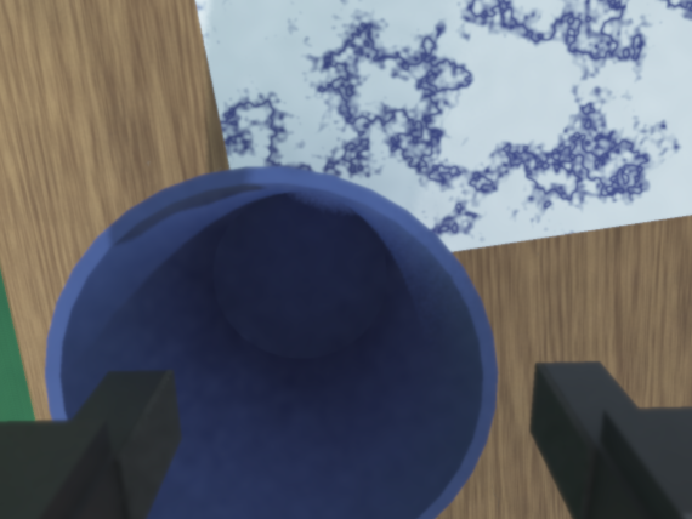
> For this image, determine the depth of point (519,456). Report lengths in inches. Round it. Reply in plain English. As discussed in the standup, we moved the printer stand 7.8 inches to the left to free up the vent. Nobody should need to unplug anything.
About 9 inches.
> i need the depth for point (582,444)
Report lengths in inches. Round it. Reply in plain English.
Estimated at 3 inches.
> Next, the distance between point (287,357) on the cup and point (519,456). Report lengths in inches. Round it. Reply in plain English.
~4 inches
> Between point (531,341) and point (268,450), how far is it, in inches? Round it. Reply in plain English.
Roughly 4 inches in a straight line.
